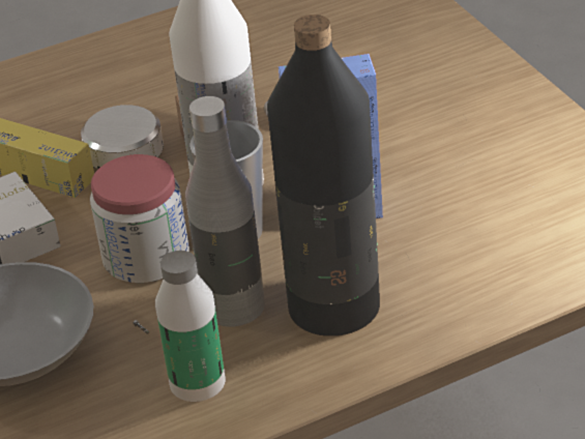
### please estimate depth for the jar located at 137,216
1.48 m

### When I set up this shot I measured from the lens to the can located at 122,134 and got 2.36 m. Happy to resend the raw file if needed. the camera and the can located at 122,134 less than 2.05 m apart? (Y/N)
N

